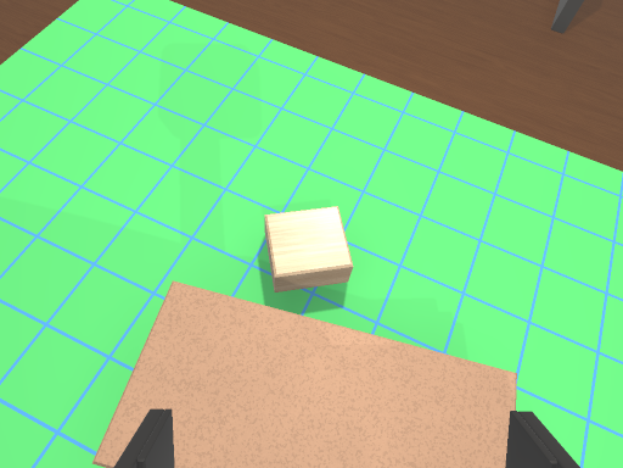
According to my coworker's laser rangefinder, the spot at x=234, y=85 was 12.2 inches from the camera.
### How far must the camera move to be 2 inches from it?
That would be 10.2 inches.

